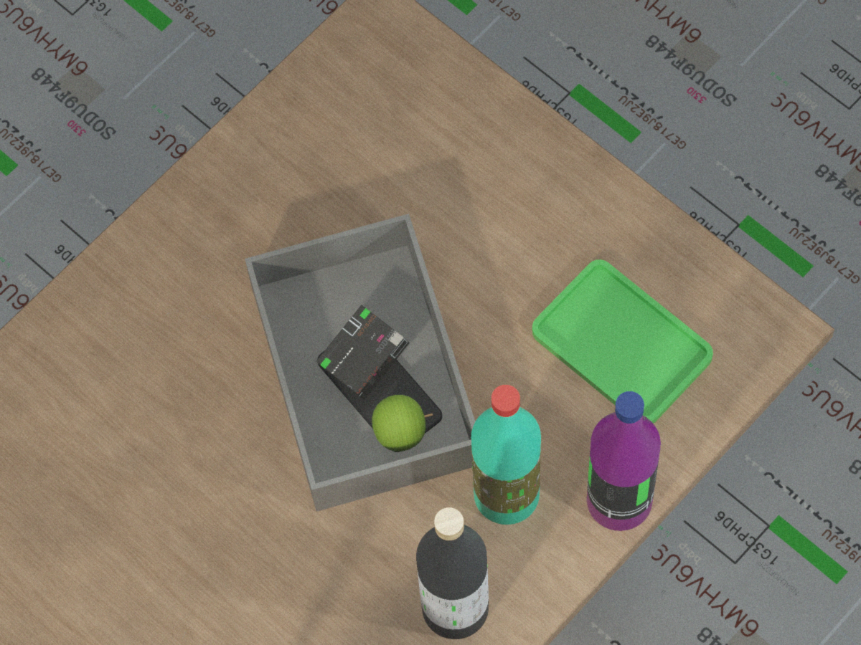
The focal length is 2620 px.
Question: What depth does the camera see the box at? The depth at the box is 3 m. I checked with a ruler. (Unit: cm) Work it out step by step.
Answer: Distance from the camera = 300.0 cm (from the question)
There's nothing to calculate: the depth is 300.0 cm.
